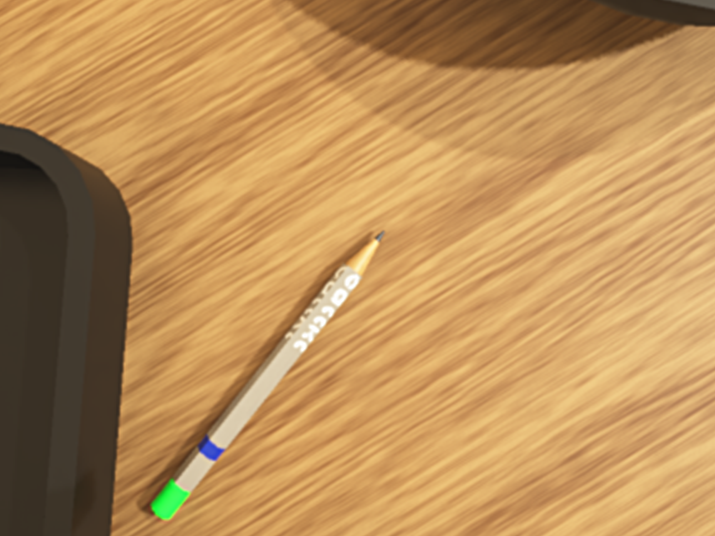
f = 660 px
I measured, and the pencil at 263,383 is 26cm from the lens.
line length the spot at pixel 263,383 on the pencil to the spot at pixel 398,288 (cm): 7
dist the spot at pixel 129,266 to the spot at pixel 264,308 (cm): 6
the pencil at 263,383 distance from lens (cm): 26
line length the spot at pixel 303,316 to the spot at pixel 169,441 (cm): 7
